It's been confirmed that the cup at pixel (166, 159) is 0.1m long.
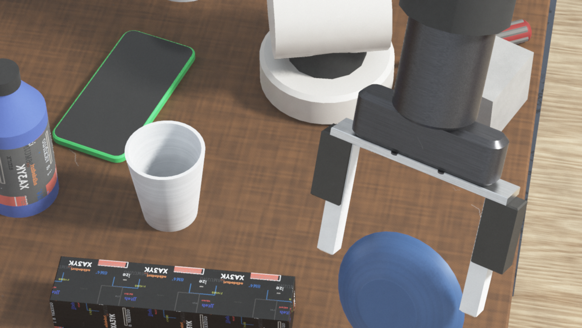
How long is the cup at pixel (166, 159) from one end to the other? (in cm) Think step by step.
Actual size = 10.0 cm (as stated)
No estimate is needed, so the answer is 10.0 cm.
